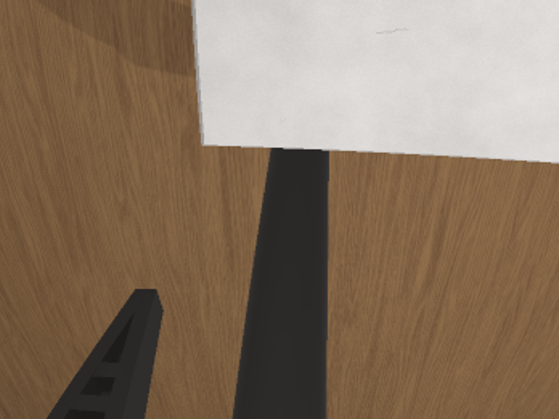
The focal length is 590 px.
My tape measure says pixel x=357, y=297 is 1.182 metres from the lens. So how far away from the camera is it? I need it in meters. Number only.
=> 1.182
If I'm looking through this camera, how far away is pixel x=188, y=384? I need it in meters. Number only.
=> 1.424
